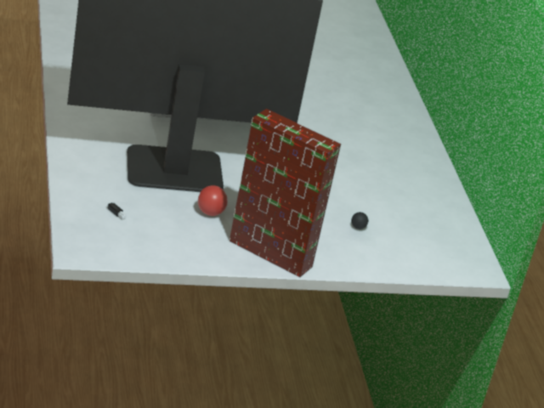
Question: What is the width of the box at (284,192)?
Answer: About 0.6 feet

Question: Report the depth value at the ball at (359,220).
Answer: About 10.6 feet

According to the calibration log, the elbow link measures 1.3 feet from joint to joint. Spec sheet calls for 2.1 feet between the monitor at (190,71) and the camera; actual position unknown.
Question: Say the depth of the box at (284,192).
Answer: About 9.9 feet

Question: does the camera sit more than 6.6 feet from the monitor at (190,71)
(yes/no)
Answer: Yes

